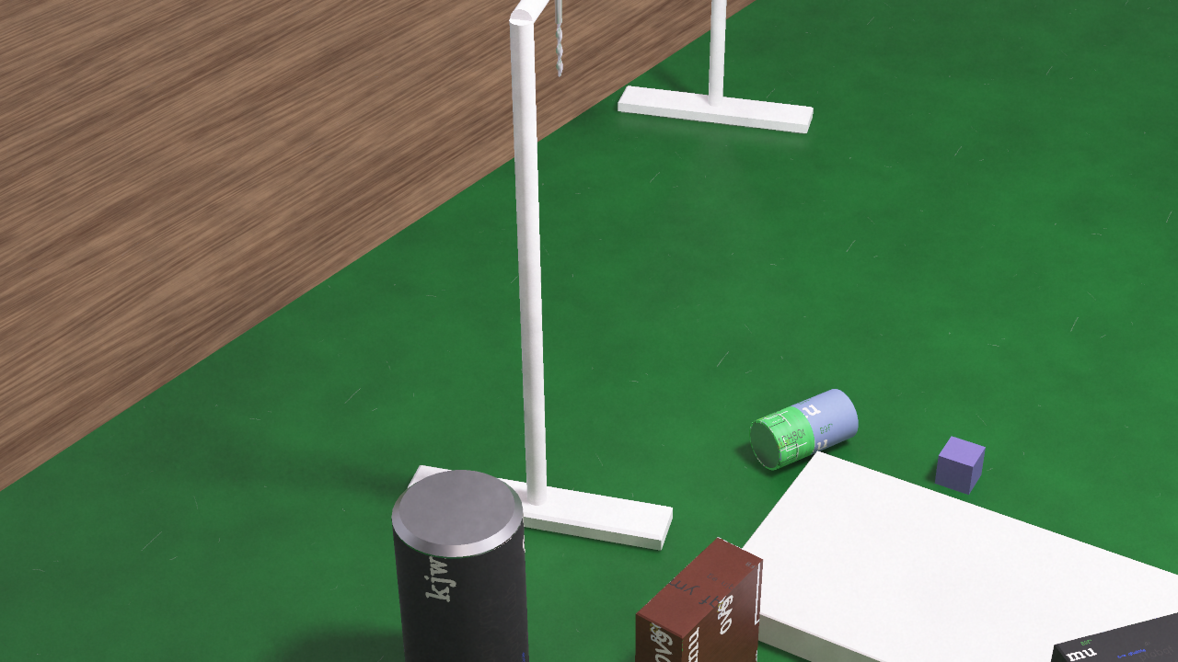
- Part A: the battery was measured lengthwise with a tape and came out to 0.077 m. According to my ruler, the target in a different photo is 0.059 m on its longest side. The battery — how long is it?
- That's given as 0.077 m.
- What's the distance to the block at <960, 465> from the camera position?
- 1.191 m from the camera.
